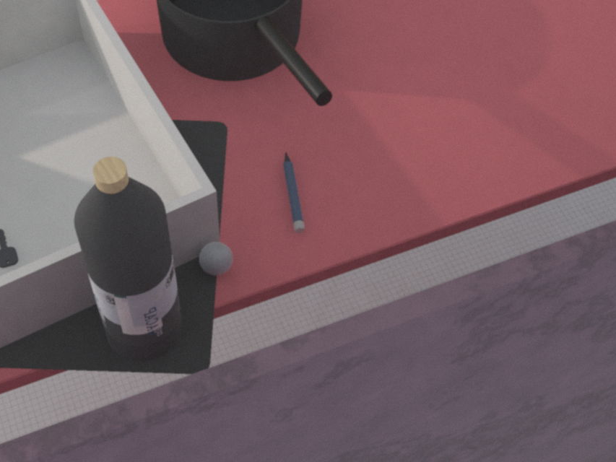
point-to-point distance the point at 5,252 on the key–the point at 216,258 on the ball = 25.7 cm
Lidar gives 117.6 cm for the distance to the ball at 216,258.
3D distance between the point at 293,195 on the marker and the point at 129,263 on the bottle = 34.2 cm
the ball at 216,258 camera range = 117.6 cm
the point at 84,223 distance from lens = 94.4 cm
